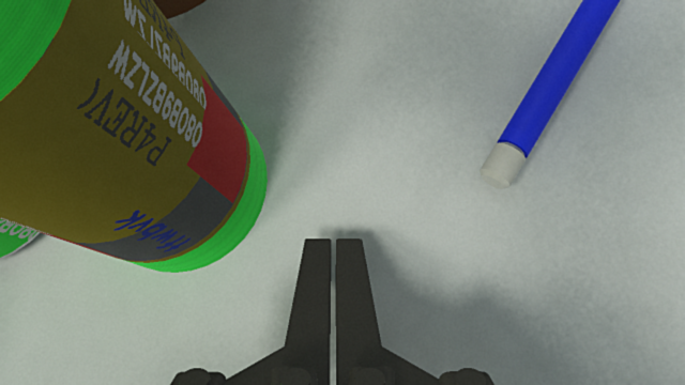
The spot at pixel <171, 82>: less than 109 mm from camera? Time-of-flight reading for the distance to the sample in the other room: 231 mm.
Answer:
yes
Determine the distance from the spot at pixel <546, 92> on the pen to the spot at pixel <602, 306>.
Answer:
48 mm
